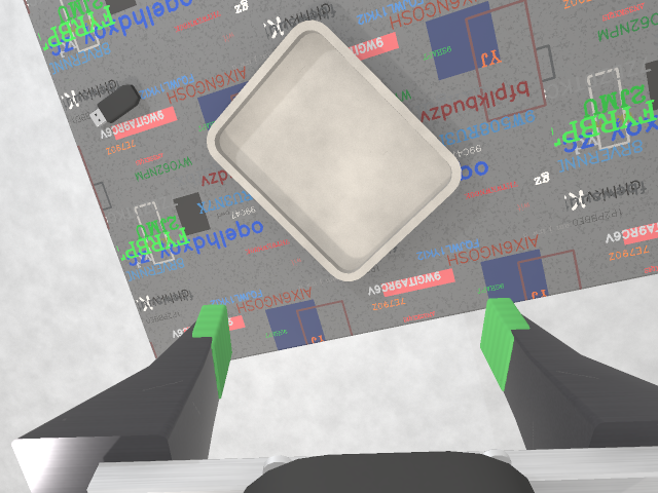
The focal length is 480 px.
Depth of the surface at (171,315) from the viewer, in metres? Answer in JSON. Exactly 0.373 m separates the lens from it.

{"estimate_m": 0.373}

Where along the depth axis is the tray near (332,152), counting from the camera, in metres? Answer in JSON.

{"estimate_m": 0.323}

